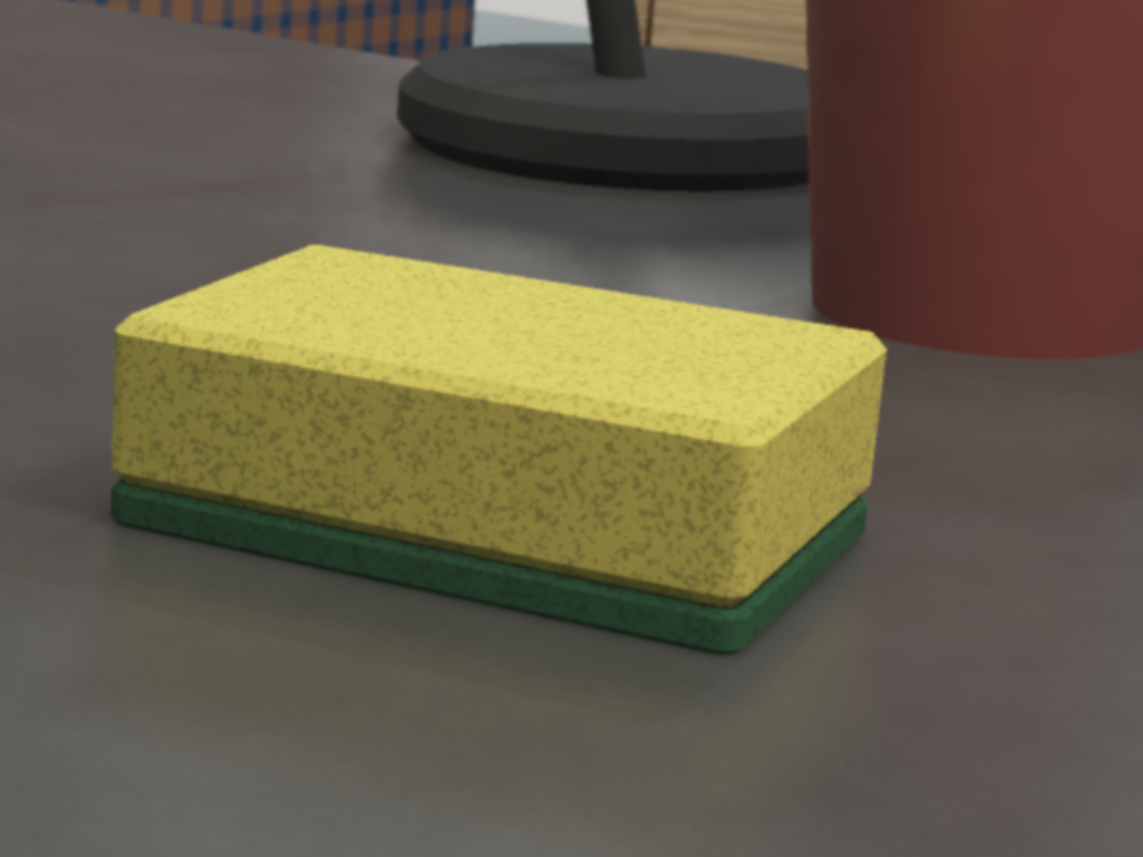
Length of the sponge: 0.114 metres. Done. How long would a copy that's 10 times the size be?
1.14 metres
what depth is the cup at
Approximately 0.485 metres
